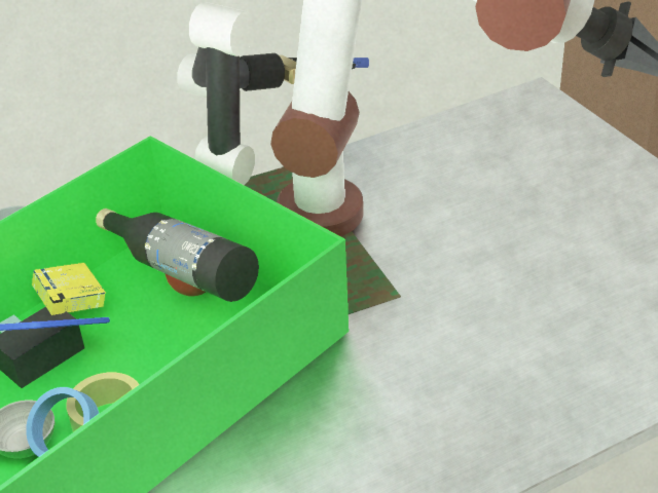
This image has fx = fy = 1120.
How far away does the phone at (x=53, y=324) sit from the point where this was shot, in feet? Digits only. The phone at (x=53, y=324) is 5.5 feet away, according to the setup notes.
5.5
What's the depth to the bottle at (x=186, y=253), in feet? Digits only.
5.8
